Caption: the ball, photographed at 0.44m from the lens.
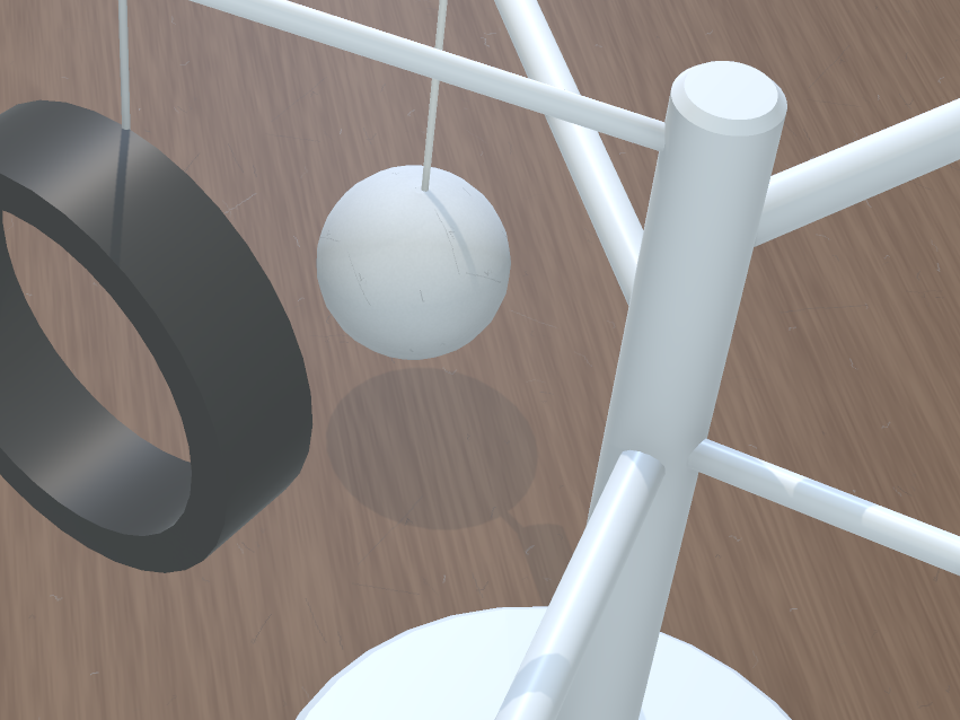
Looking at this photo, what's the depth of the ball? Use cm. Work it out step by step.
Depth = 44.0 cm (your figure)
There's nothing to calculate: the depth is 44.0 cm.
